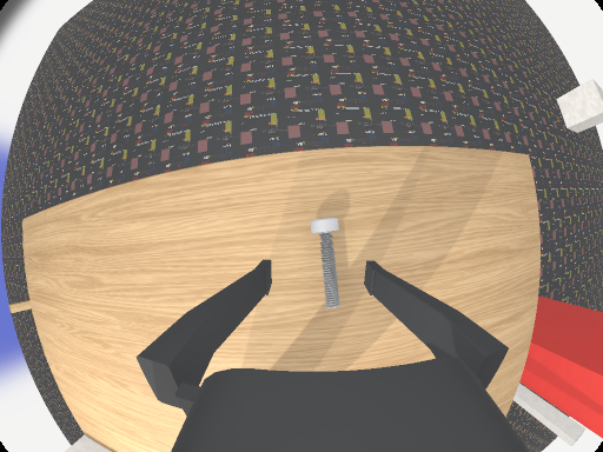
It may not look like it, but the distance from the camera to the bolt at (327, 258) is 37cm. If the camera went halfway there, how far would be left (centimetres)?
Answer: That would be 18.5cm.
